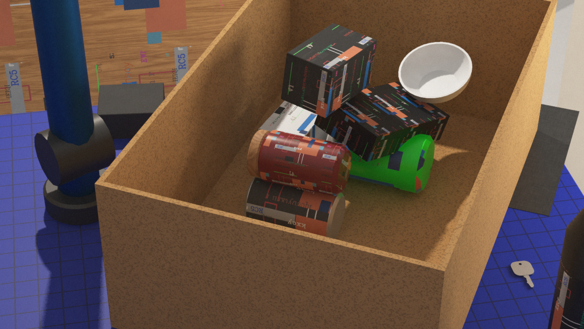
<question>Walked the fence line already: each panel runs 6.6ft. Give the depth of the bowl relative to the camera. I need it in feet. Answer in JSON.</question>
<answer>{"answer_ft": 5.8}</answer>
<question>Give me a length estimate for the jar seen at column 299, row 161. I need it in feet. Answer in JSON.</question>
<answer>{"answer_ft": 0.4}</answer>
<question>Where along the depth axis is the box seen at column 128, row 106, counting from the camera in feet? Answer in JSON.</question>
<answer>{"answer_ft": 5.9}</answer>
